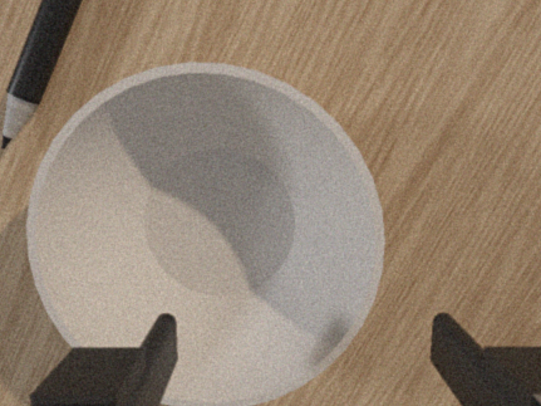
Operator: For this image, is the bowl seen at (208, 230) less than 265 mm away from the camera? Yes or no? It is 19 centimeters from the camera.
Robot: yes
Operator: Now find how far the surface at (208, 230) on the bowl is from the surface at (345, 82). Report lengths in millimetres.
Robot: 93 mm
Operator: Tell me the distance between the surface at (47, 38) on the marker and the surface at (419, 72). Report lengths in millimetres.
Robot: 161 mm
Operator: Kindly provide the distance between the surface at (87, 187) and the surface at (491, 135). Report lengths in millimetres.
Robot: 179 mm
